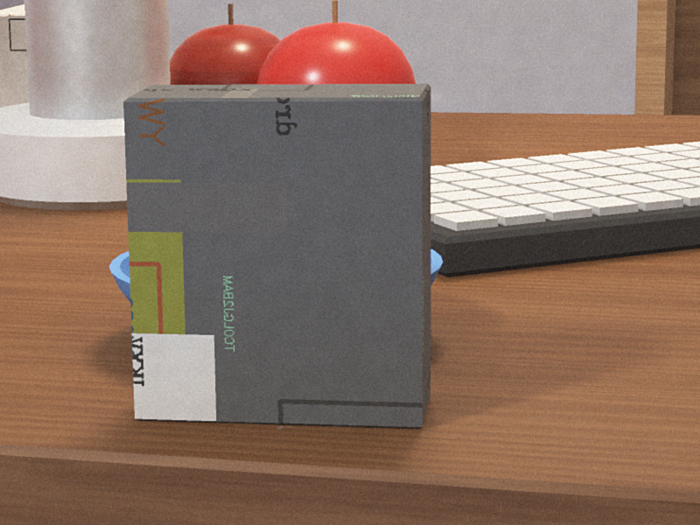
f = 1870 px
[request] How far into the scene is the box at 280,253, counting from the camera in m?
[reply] about 0.46 m
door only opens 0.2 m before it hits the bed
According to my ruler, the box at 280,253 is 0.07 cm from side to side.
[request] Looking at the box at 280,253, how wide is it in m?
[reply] It looks closer to 0.07 m, so I'd double-check that 0.07 cm.
